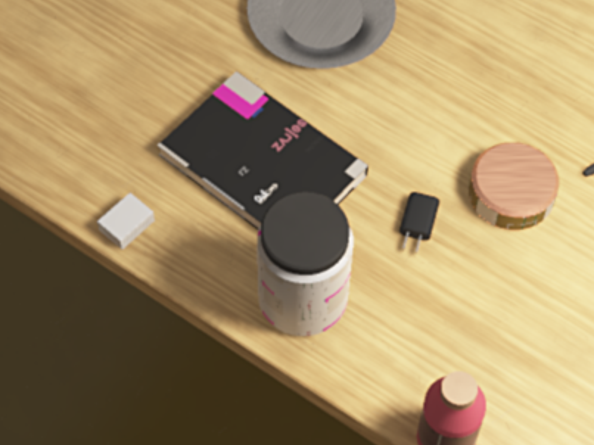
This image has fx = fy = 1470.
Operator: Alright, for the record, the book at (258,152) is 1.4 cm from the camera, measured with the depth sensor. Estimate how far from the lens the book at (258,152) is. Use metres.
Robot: That 1.4 cm doesn't fit this picture. I'd estimate 1.4 m.
